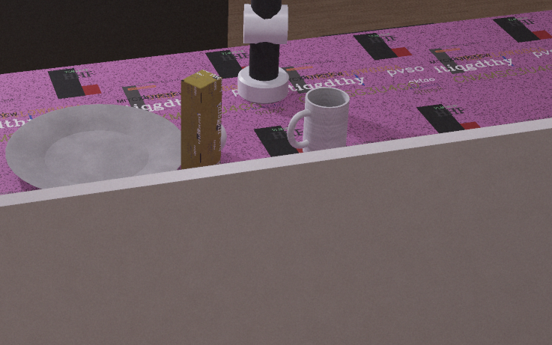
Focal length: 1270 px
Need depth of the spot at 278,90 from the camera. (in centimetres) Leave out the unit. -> 203.1
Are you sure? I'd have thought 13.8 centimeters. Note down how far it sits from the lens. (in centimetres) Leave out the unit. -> 203.1
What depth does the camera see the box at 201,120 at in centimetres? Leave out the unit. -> 171.7
